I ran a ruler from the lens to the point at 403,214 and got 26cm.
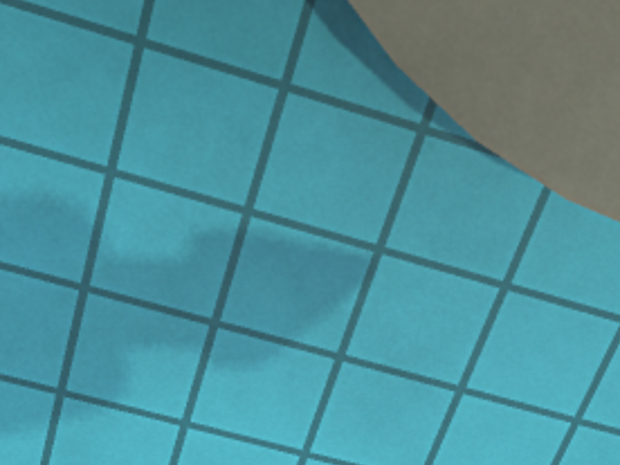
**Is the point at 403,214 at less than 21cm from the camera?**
no

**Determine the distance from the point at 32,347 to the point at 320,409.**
around 8cm

